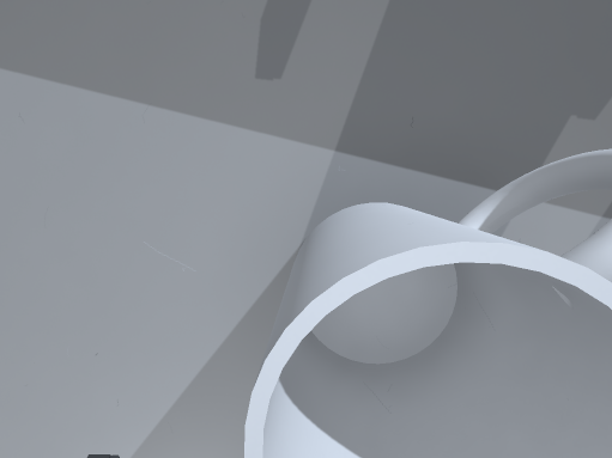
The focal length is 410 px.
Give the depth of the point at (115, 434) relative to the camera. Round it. ~7 inches.
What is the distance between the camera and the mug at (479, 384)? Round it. ~5 inches.
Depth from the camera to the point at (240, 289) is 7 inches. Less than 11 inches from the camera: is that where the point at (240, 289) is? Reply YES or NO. YES.
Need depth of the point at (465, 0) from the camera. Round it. ~6 inches.
